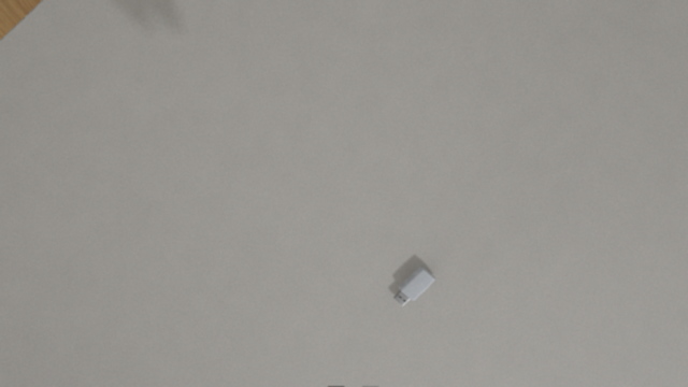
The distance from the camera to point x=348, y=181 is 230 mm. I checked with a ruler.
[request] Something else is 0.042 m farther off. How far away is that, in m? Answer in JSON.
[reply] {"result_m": 0.272}
